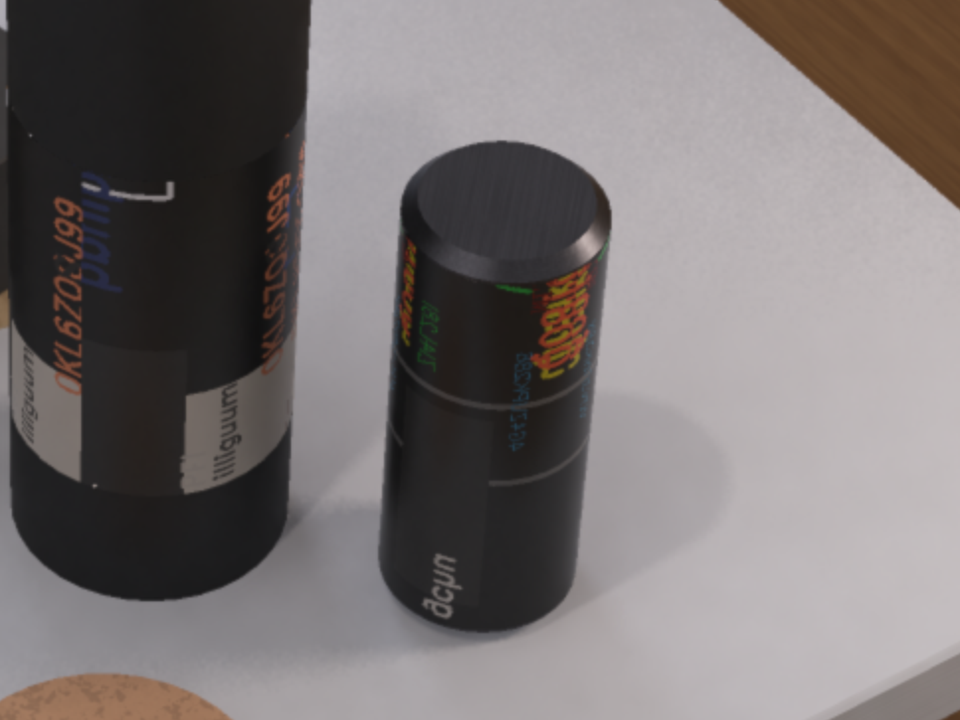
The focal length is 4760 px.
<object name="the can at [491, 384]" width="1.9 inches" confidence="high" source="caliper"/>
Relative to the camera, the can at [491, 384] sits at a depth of 44.5 inches.
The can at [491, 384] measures 1.9 inches across.
